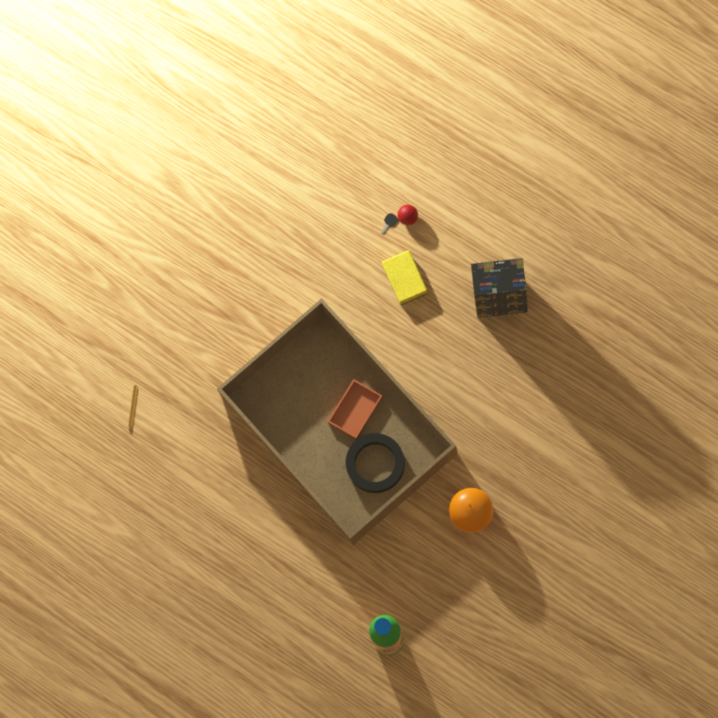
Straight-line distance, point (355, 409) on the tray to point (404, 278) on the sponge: 0.27 m.
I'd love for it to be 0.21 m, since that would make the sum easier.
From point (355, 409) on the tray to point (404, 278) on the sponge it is 0.27 m.
